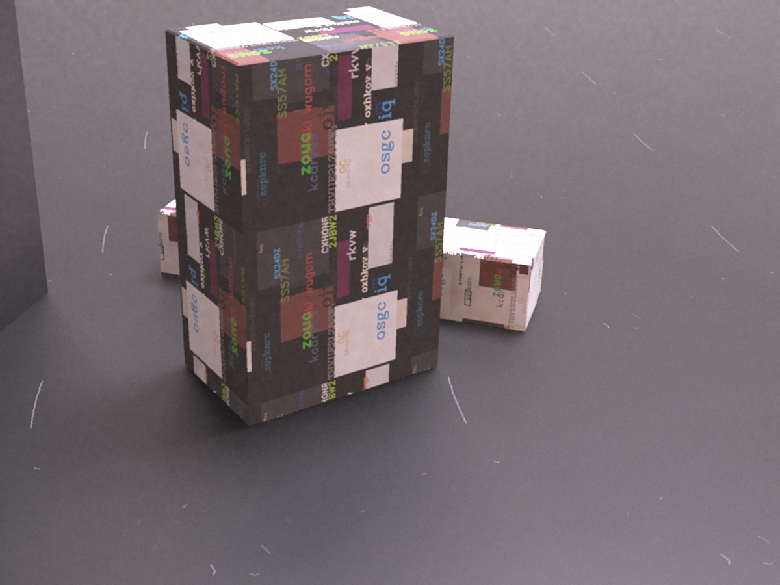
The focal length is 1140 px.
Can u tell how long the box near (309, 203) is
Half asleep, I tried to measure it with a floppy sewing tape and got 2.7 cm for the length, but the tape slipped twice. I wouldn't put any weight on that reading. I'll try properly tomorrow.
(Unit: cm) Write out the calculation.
Distance ~ 50.6 cm
Edges: (308, 14), (331, 400)
Apparent size = sqrt((331 - 308)**2 + (400 - 14)**2) = 387 px
Actual size = distance * apparent size / focal length = 50.6 * 387 / 1140 = 17.2 cm
